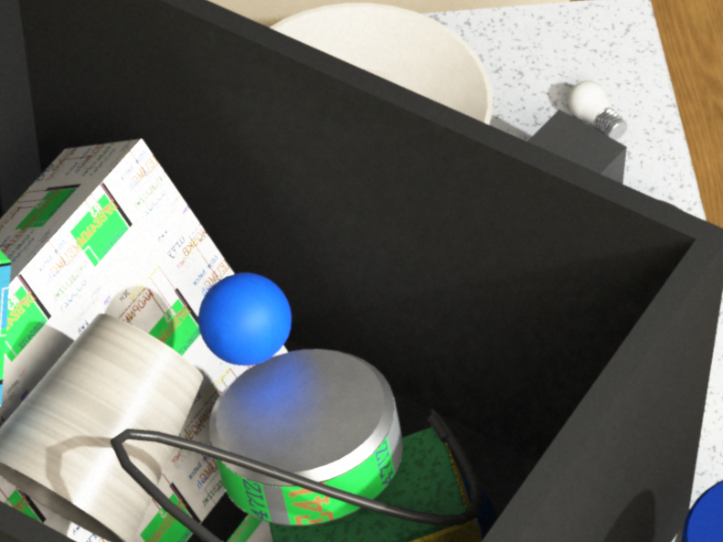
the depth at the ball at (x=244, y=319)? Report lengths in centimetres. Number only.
127
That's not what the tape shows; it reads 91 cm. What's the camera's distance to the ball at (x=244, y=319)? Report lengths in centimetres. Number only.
91
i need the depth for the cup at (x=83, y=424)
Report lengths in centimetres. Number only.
88
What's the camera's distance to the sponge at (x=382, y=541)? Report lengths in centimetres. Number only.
90
